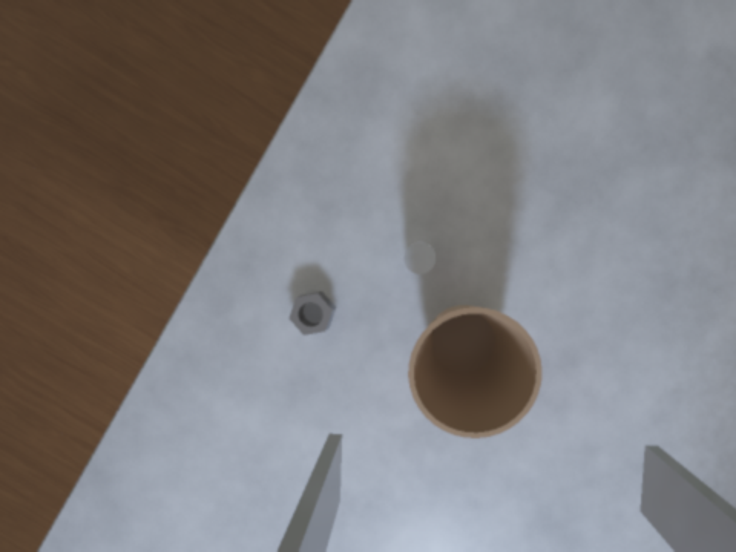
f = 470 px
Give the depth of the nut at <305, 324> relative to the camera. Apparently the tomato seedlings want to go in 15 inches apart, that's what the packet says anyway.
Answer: It's about 12.6 inches away.
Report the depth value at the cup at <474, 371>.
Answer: Depth: 12.4 inches.
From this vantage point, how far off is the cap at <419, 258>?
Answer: Somewhere near 11.3 inches.
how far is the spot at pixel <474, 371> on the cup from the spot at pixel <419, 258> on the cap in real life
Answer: 3.5 inches or so.
